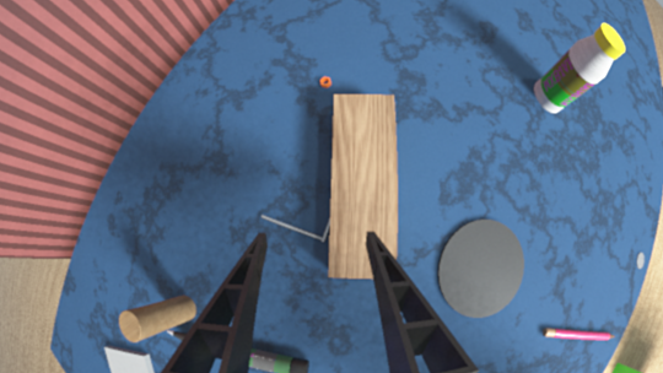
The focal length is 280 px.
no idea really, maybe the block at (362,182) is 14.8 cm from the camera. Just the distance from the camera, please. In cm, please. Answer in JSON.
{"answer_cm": 20.5}

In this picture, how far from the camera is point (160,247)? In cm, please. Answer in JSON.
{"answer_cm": 24.7}

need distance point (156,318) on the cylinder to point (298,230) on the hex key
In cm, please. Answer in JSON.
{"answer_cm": 14.5}

